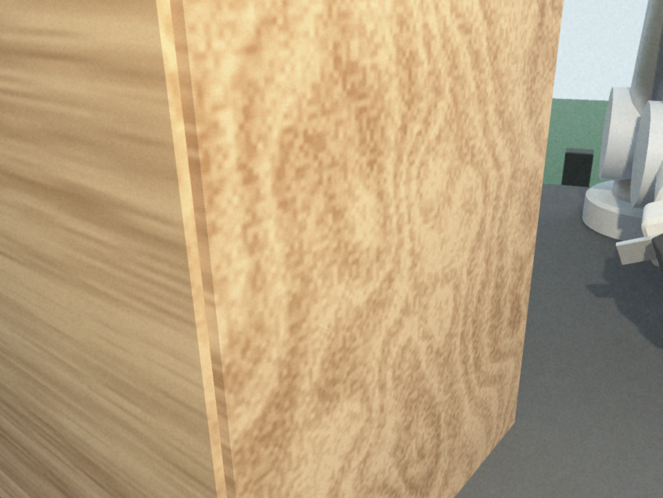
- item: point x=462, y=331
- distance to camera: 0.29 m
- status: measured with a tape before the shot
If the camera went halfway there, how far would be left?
That would be 0.145 m.
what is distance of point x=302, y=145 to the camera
0.171 m from the camera.
